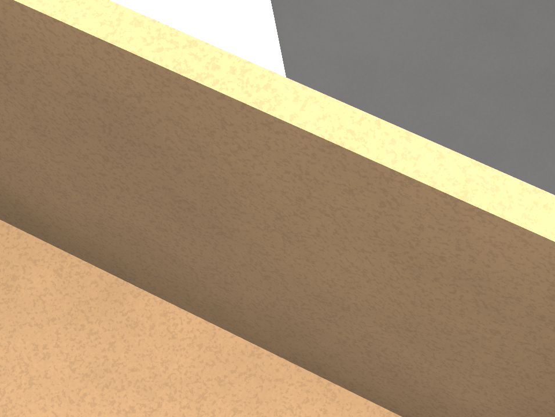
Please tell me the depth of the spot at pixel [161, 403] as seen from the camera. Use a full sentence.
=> The camera is separated from the spot at pixel [161, 403] by 0.303 meters.
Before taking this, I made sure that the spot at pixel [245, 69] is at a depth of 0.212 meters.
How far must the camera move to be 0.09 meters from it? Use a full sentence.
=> That would be 0.122 meters.
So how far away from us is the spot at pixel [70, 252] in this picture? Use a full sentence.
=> The depth at the spot at pixel [70, 252] is 0.321 meters.
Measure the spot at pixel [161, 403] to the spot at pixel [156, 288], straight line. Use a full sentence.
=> Going straight from the spot at pixel [161, 403] to the spot at pixel [156, 288] covers 0.031 meters.
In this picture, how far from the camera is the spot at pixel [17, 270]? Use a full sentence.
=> The depth at the spot at pixel [17, 270] is 0.32 meters.
